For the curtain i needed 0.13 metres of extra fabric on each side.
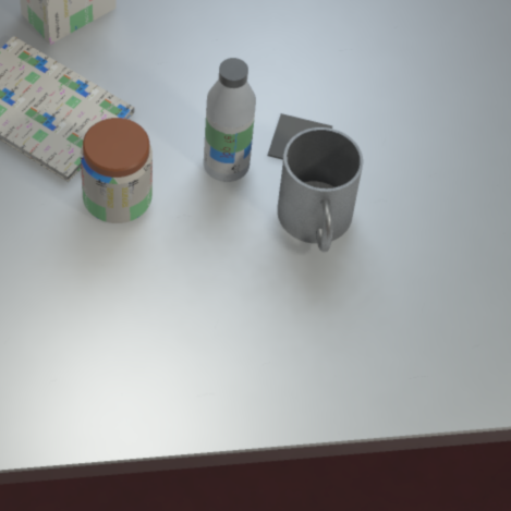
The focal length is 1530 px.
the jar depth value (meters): 1.56
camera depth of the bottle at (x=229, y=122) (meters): 1.59
